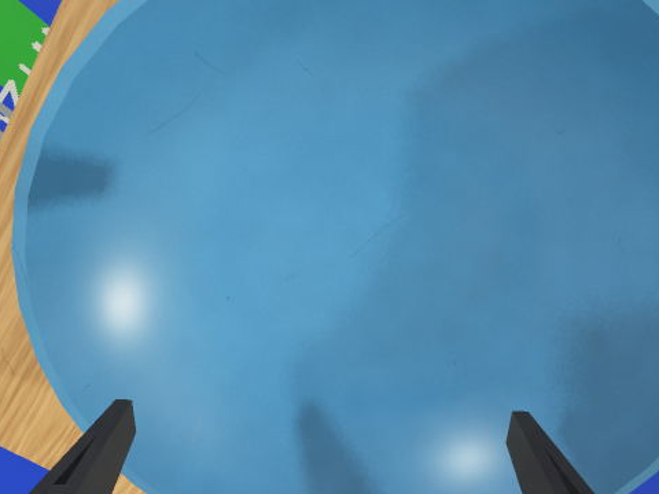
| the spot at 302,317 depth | 176 millimeters. |
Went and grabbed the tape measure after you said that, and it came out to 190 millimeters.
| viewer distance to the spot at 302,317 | 190 millimeters. |
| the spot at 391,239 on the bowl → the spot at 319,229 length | 23 millimeters. |
